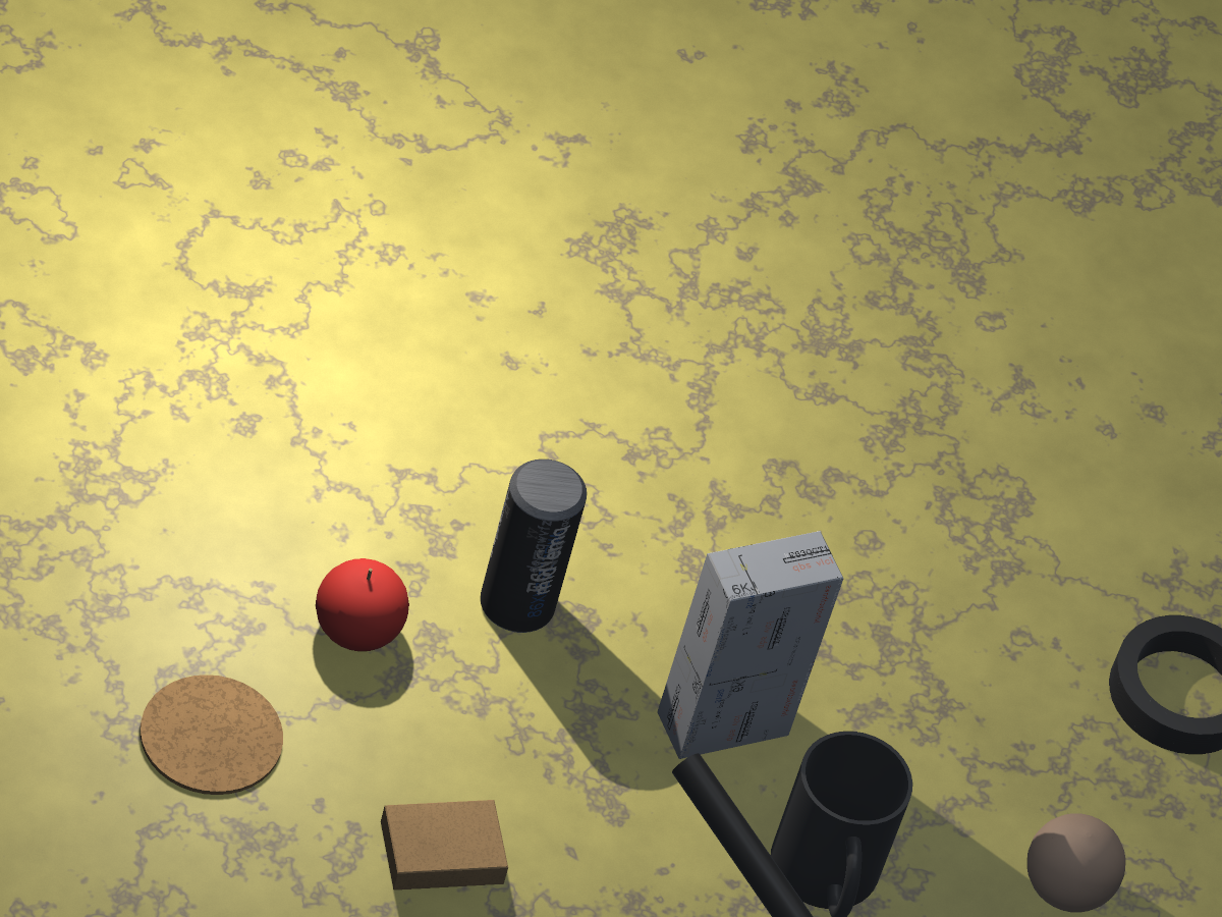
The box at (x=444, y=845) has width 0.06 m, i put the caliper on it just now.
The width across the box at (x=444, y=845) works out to 0.06 m.
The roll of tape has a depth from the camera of 2.7 m.
